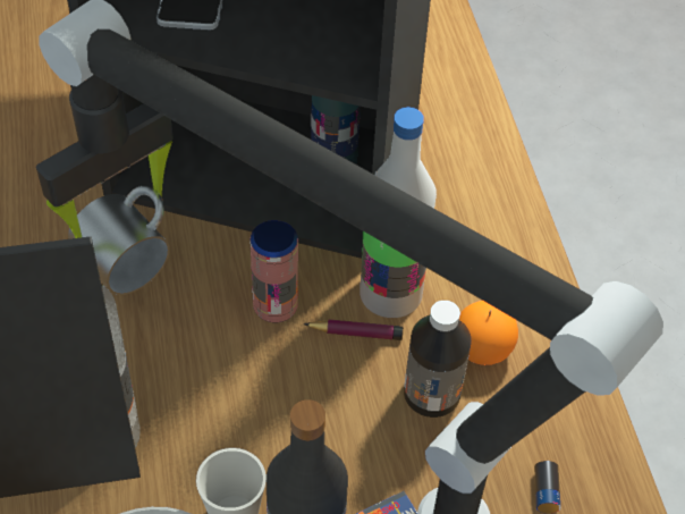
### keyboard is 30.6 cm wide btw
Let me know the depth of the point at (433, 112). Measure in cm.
169.9 cm

